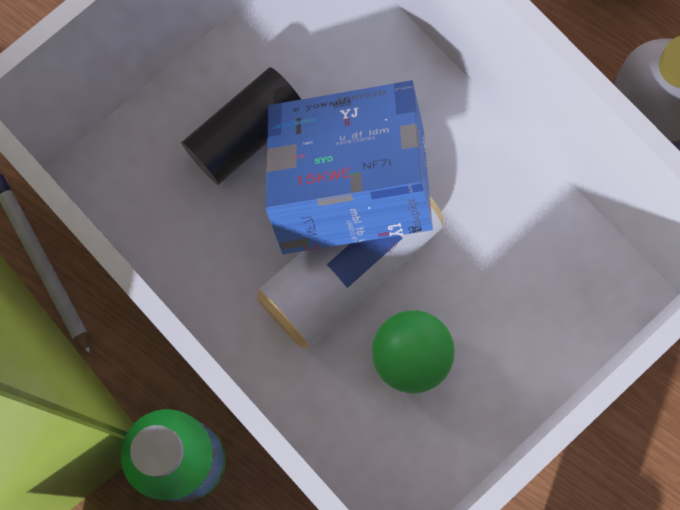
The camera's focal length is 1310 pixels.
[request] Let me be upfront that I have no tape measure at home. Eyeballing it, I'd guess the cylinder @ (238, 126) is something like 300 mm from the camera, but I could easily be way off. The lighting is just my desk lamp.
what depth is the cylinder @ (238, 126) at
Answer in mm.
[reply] approx. 917 millimetres
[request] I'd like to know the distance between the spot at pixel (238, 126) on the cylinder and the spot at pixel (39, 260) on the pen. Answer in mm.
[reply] approx. 170 millimetres
